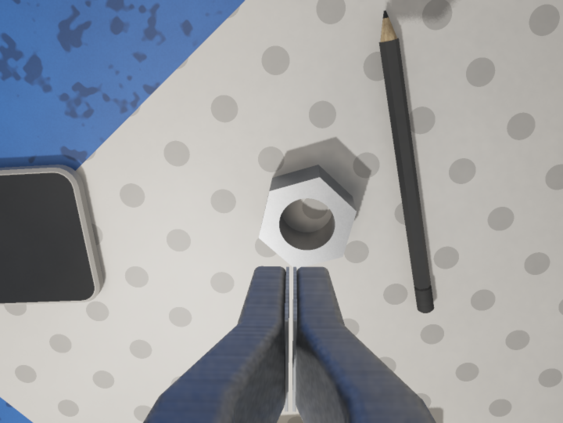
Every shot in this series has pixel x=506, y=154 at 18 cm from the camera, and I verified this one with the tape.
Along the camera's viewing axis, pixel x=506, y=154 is 18 cm out.
